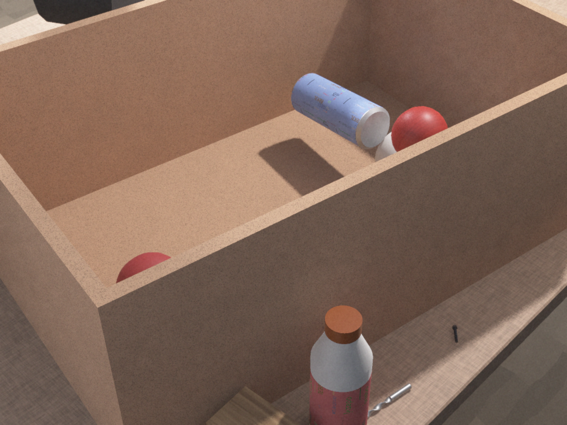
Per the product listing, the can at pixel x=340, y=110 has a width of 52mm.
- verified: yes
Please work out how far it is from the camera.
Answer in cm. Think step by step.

True span = 5.2 cm (from the question)
Endpoints: (329, 129), (350, 91)
Span in pixels = √((350 - 329)² + (129 - 91)²) = 43 px
Focal length ≈ 840 px
Depth = focal length · true span / span in pixels = 840 · 5.2 / 43 = 101.6 cm
